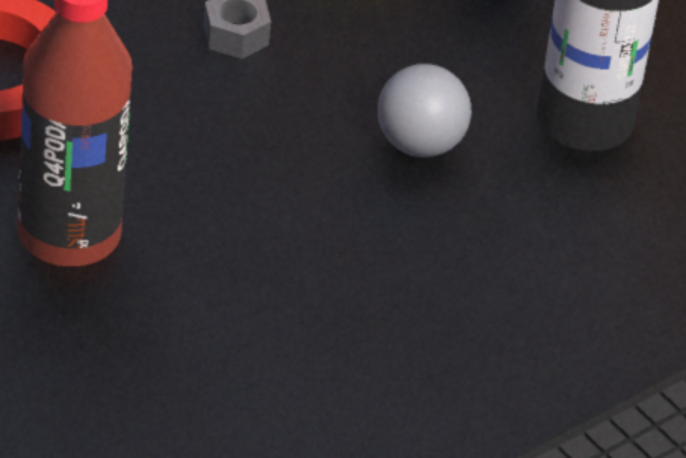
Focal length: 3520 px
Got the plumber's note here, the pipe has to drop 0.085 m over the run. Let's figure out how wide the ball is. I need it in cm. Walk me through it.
Distance from the camera ≈ 213.6 cm
Edges: (392, 77), (457, 143)
Span in the image = √((457 − 392)² + (143 − 77)²) = 93 px
Physical span = distance from the camera × span in the image / focal length = 213.6 × 93 / 3520 = 5.6 cm
